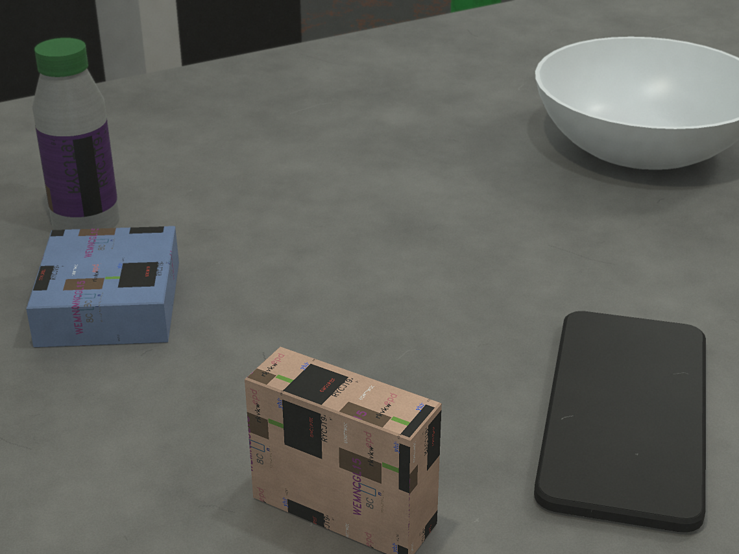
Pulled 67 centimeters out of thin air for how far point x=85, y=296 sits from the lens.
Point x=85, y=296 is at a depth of 65 centimeters.
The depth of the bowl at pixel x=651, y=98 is 91 centimeters.
